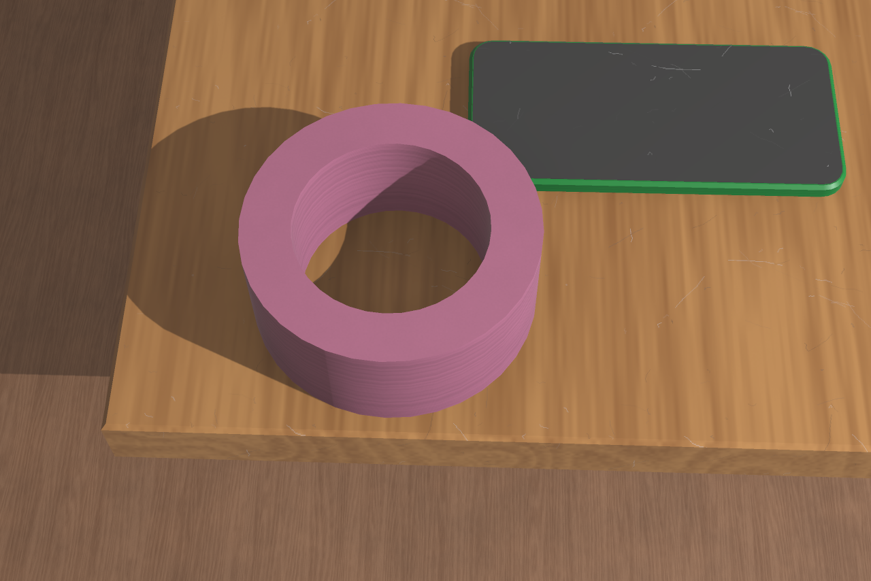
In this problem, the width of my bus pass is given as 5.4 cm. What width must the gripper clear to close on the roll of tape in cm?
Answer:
11.3
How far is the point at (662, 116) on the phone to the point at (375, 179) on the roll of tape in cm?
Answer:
13.1
